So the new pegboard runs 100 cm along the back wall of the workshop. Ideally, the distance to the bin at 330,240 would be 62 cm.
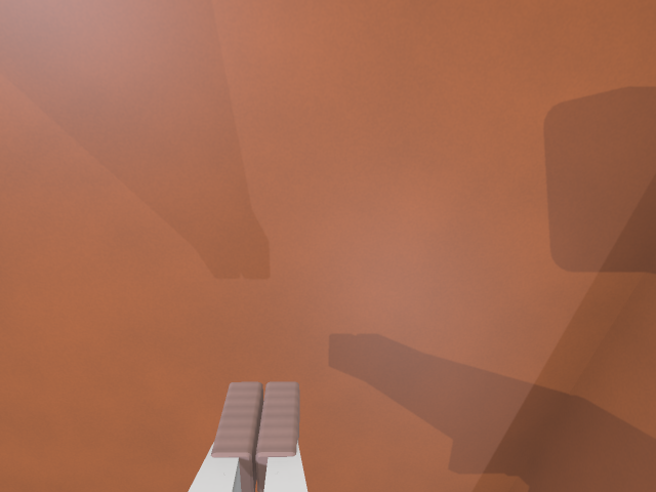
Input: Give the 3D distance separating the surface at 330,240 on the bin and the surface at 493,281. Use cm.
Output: About 5 cm apart.
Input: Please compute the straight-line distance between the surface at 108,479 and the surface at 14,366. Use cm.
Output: Roughly 6 cm in a straight line.
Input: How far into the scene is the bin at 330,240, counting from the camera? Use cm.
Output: Maybe 12 cm.
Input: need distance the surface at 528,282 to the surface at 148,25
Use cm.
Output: It's about 12 cm.
